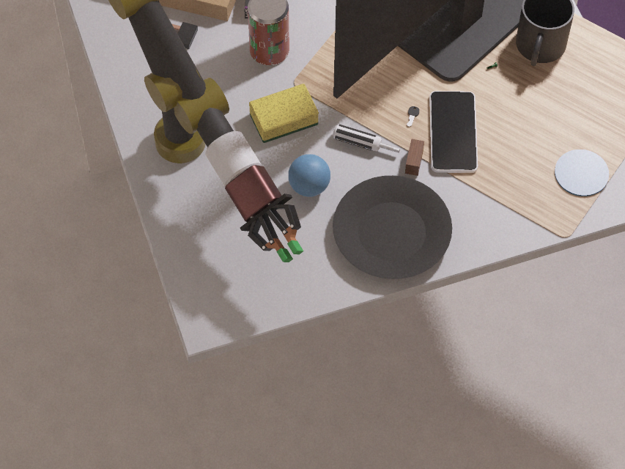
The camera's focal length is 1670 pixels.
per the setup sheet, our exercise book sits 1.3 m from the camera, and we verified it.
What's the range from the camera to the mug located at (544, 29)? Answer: 2.68 m
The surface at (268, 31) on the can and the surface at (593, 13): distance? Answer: 1.16 m
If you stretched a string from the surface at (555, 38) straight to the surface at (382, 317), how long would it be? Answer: 0.89 m
